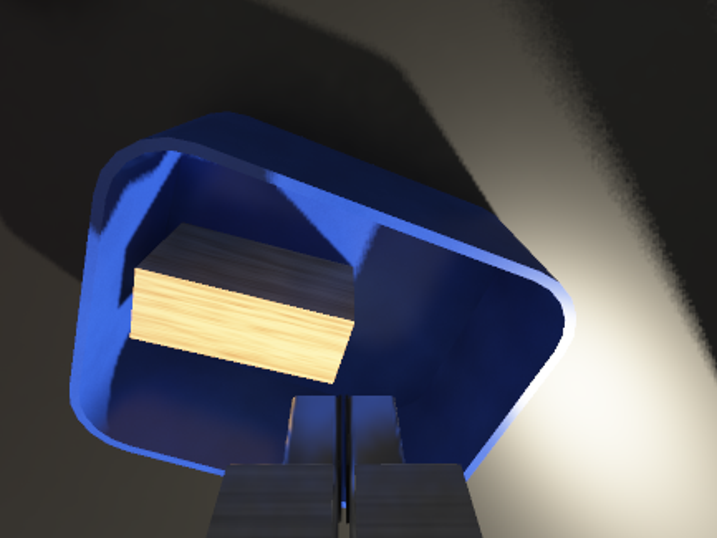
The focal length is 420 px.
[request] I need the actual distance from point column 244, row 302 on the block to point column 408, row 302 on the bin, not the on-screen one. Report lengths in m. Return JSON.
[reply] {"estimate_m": 0.087}
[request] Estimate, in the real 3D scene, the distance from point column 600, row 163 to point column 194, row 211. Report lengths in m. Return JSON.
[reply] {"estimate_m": 0.177}
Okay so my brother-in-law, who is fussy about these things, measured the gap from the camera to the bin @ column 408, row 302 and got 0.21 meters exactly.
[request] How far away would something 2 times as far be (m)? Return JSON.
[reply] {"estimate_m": 0.42}
